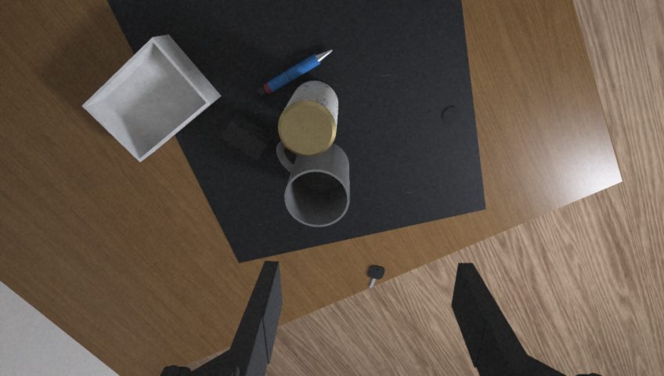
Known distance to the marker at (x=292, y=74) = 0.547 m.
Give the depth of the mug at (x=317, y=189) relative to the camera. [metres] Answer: 0.647 m
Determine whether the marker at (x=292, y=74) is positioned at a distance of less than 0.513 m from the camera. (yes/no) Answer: no
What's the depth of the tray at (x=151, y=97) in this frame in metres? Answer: 0.584 m
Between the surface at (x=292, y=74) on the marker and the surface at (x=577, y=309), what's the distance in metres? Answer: 1.813 m
